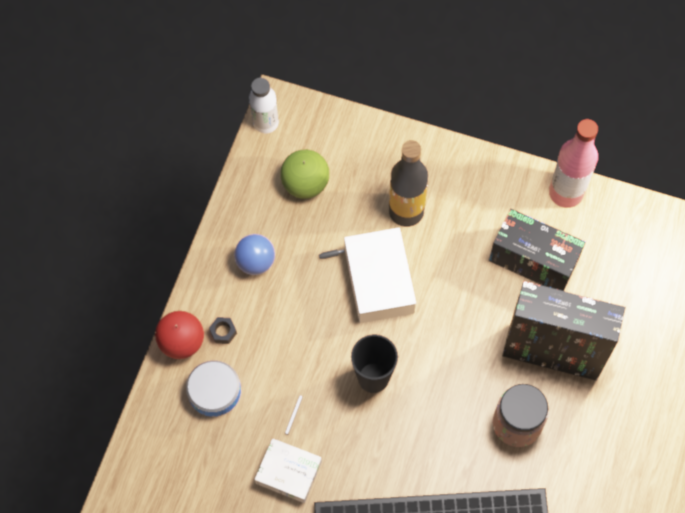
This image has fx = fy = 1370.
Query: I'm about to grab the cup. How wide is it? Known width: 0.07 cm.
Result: About 0.07 m, going by the photo. Is 0.07 cm a typo?
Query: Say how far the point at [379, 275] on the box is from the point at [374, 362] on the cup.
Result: about 0.14 m
